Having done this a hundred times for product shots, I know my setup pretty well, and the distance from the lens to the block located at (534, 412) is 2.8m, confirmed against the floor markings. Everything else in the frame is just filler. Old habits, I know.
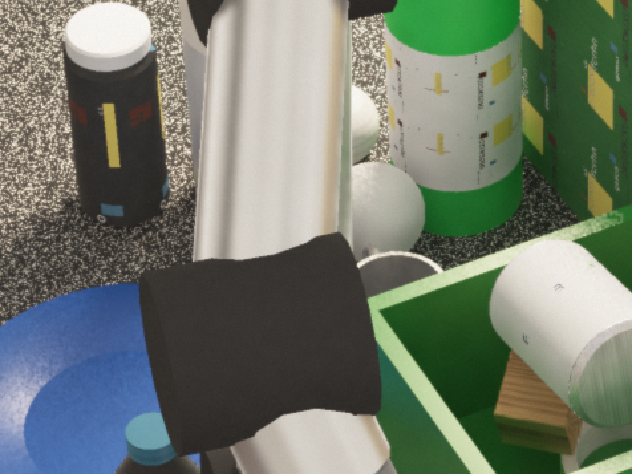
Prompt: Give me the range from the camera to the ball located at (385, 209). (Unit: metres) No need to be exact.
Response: 3m

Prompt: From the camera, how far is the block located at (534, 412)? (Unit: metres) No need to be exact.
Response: 2.8m

